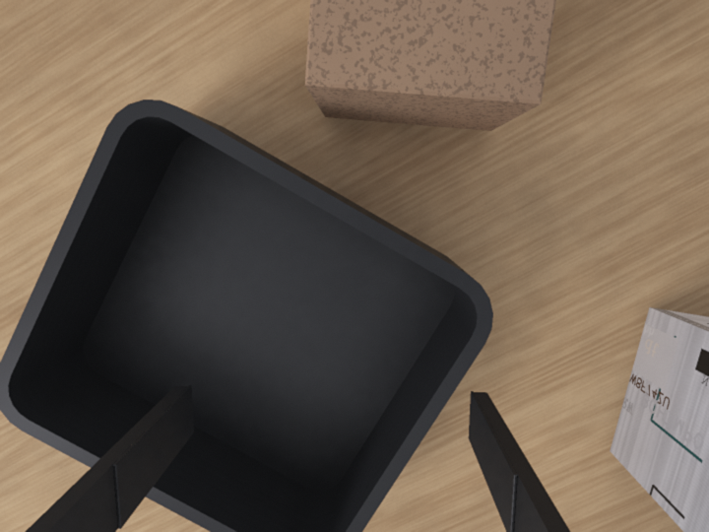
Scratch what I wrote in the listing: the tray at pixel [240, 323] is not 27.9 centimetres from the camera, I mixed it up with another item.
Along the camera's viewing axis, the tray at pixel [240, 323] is 18.8 centimetres out.
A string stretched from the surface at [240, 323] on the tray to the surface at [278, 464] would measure 6.5 centimetres.
